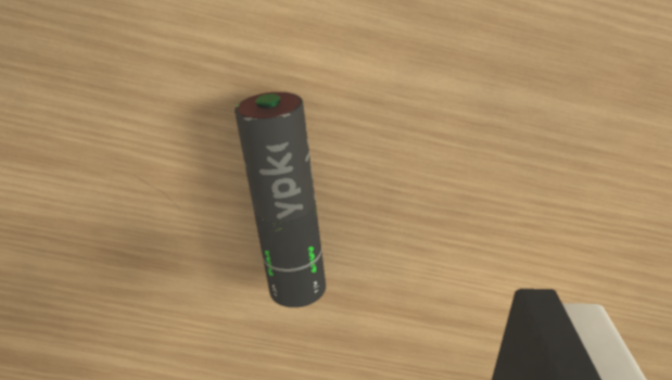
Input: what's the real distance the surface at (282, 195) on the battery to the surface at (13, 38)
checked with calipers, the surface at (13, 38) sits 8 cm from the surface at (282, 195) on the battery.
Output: 8 cm
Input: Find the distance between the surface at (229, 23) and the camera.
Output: 14.8 cm
